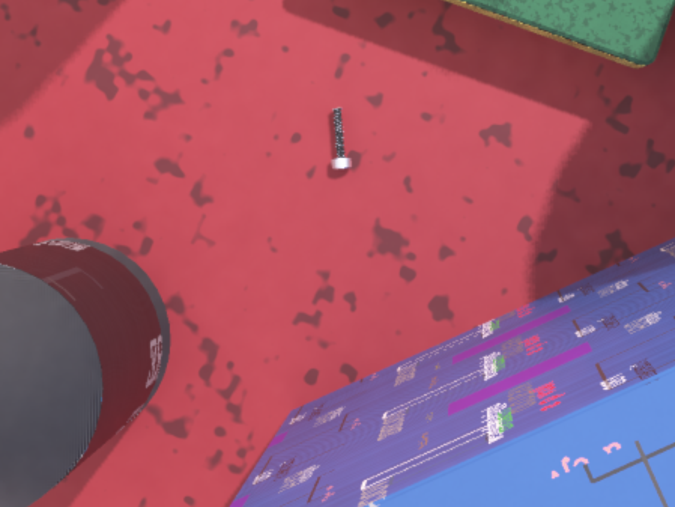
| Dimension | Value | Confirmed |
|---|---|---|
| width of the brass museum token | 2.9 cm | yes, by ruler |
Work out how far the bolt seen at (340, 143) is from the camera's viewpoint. 50.7 cm
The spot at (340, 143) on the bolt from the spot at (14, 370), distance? 14.7 cm
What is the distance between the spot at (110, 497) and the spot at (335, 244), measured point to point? 9.8 cm
